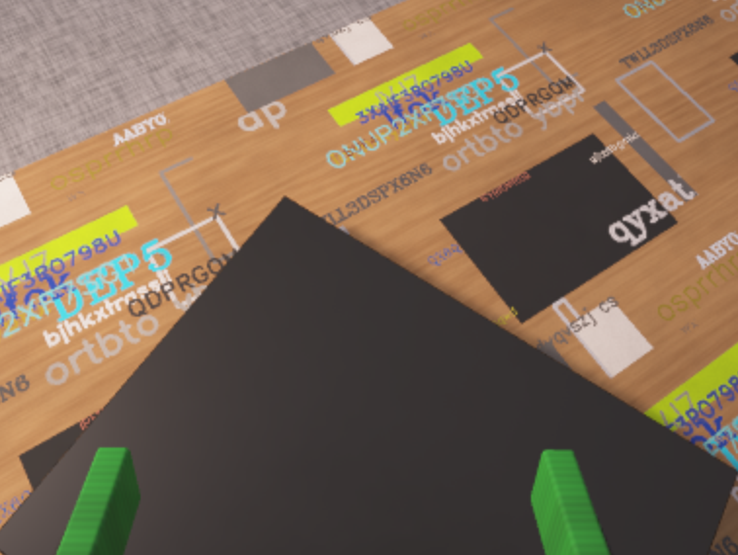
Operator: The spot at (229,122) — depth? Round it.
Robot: approximately 12 in
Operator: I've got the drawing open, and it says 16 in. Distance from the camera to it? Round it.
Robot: 16 in
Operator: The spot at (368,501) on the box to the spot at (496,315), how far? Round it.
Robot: approximately 5 in
